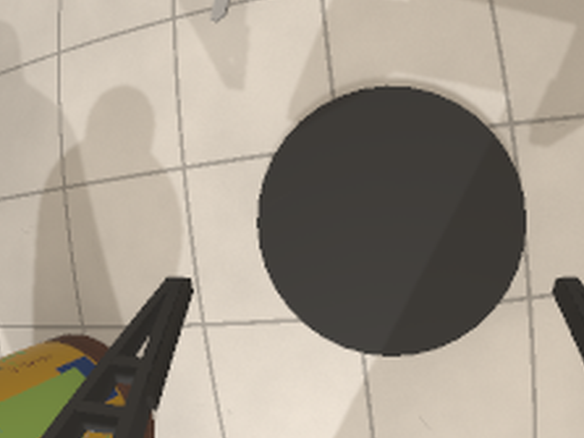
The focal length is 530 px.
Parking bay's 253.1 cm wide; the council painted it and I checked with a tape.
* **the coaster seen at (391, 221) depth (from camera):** 16.8 cm
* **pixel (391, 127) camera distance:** 16.6 cm
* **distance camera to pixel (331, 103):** 17.1 cm
